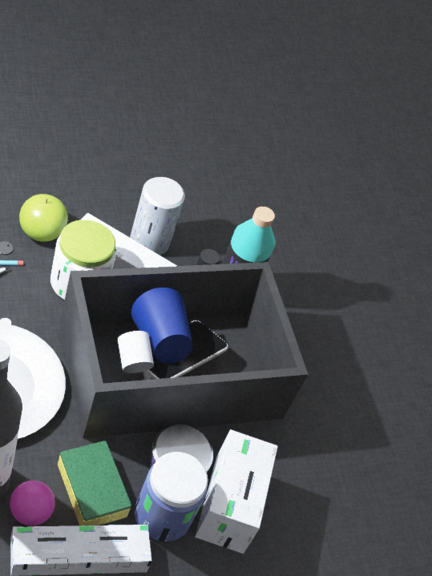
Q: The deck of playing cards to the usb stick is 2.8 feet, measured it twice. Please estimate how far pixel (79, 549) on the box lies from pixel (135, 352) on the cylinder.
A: 0.9 feet
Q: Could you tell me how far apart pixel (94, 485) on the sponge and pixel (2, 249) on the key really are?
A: 1.4 feet
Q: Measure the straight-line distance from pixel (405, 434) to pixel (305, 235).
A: 1.3 feet
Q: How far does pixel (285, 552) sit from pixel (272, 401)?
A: 0.7 feet
